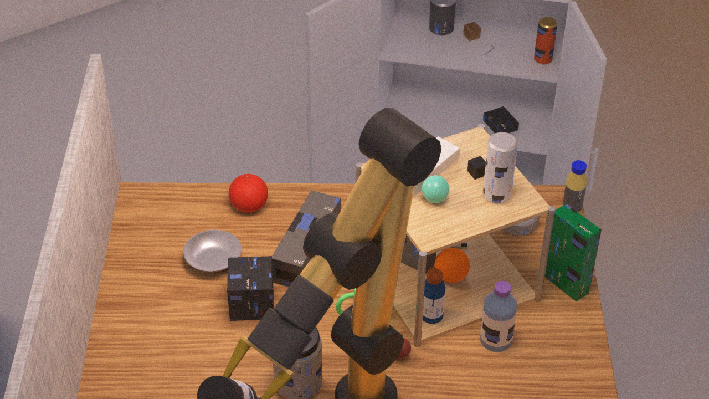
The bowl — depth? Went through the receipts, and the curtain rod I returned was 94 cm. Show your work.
True size ~ 11.6 cm
Opposite edges: (183, 251), (241, 251)
Apparent size = 241 - 183 = 58 px
Focal length ~ 1280 px
Depth = focal length * true size / apparent size = 1280 * 11.6 / 58 = 256.0 cm
